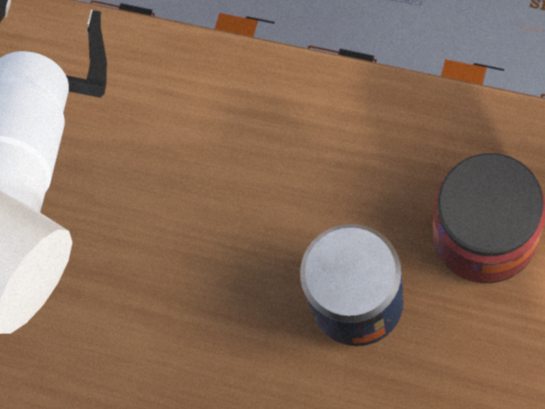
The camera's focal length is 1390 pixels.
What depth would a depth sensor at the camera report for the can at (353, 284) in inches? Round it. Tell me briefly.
Depth: 40 inches.
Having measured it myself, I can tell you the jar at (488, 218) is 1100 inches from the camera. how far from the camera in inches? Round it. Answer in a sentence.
1100 inches can't be right. It looks like about 41 inches.
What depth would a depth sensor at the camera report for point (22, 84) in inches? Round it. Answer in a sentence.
It's 38 inches away.
